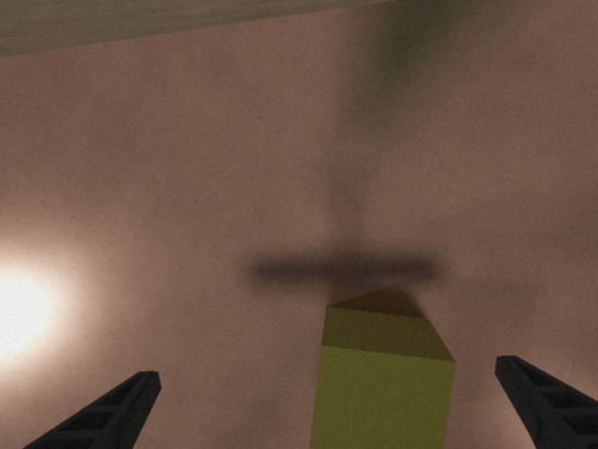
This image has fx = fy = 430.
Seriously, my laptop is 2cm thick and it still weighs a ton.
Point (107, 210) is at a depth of 22cm.
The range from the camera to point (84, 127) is 21cm.
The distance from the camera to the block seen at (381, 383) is 16cm.
